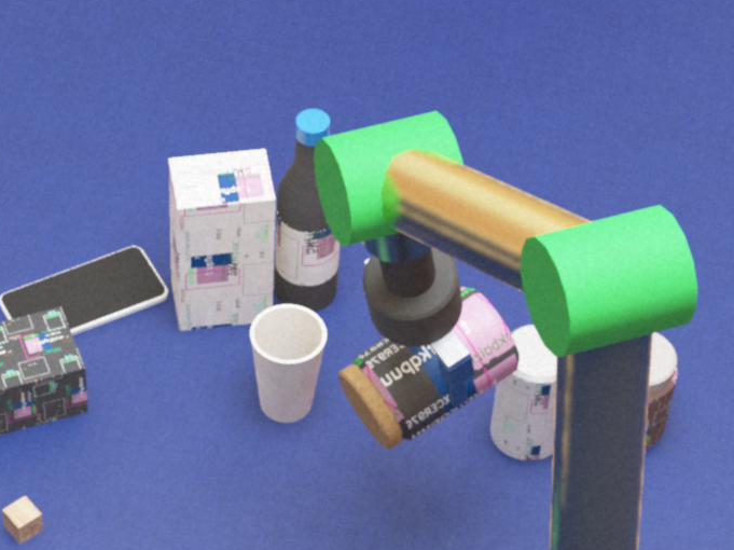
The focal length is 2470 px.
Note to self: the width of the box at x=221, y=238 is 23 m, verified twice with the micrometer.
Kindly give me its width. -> It looks closer to 0.1 m, so I'd double-check that 23 m.
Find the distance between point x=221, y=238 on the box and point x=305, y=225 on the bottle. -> approximately 0.08 m
